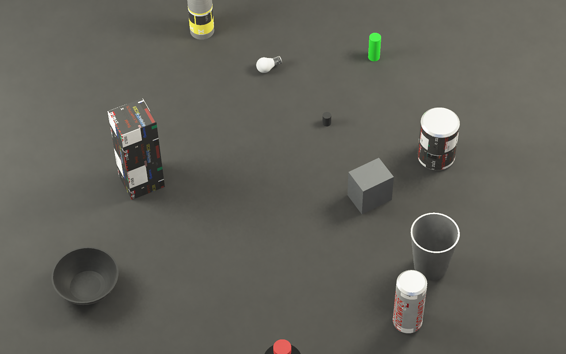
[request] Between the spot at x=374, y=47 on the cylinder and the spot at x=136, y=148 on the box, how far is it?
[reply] ~0.58 m
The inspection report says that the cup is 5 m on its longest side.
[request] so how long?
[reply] 5 m can't be right. It looks like about 0.13 m.
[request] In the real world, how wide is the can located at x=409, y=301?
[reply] ~0.05 m
